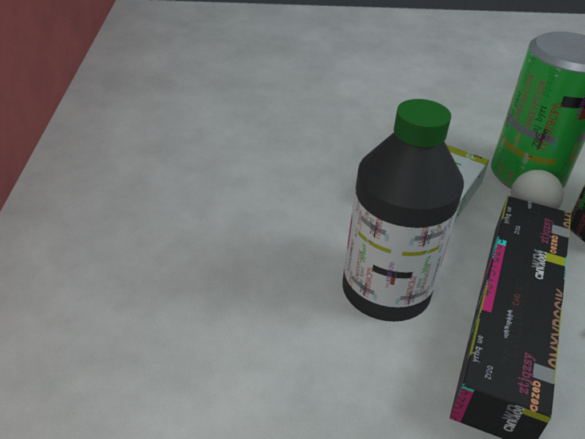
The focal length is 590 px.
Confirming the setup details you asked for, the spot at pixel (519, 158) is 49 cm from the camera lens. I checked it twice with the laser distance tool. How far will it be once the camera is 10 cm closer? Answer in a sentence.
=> It works out to 39 cm.
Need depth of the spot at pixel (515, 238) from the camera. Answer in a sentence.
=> In camera coordinates, the spot at pixel (515, 238) has a depth of 41.2 cm.
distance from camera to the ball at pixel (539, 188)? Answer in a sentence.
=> The distance from the camera to the ball at pixel (539, 188) is 45.7 cm.
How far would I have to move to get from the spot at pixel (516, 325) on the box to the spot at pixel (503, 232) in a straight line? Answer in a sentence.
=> Measured point to point, the spot at pixel (516, 325) on the box and the spot at pixel (503, 232) are 8.5 cm apart.
